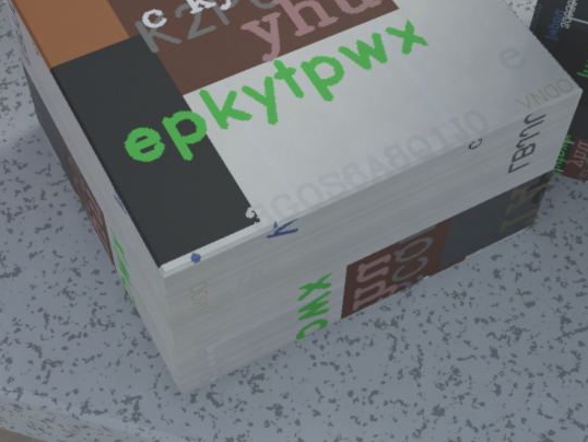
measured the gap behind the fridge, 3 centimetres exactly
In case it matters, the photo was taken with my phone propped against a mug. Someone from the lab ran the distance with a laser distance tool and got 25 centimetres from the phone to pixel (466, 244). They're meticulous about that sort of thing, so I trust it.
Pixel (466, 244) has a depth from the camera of 25 centimetres.
